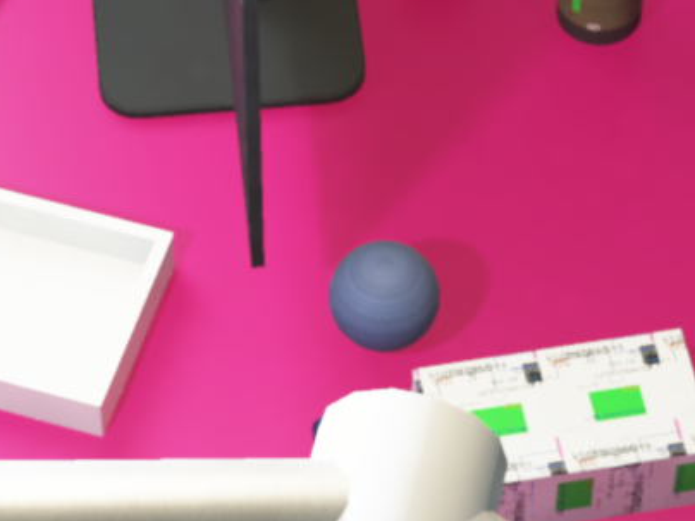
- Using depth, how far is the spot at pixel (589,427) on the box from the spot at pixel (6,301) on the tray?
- approximately 37cm
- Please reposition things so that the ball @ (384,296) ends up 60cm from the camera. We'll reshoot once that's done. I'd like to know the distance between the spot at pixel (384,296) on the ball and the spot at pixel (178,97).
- approximately 24cm
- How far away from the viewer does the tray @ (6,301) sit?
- approximately 223cm
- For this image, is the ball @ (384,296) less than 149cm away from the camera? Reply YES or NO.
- NO
